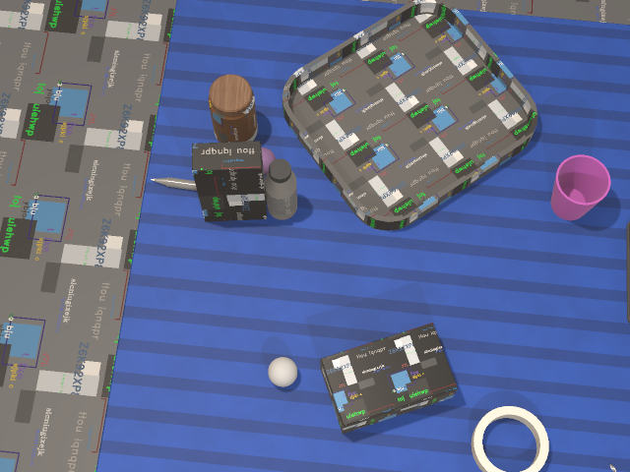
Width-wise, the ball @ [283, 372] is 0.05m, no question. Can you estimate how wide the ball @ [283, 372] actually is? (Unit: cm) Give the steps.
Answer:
Real size = 5.0 cm, as given
So the width is 5.0 cm.
